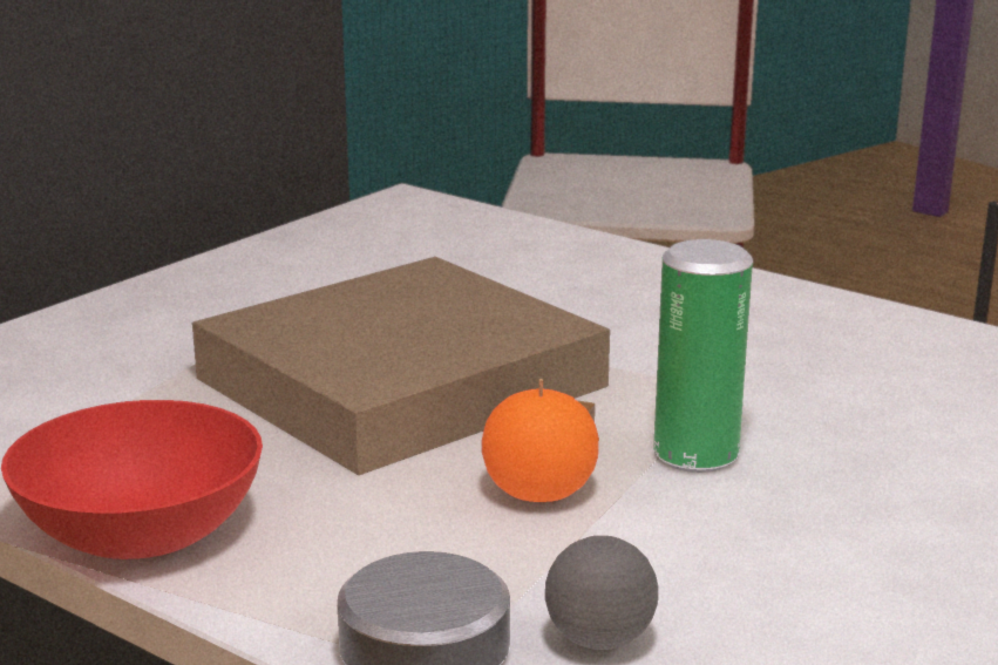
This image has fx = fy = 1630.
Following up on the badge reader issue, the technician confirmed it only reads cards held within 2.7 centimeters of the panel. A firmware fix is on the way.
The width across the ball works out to 5.5 centimeters.
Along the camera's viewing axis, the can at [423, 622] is 77.6 centimeters out.
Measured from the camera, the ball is 78.6 centimeters away.
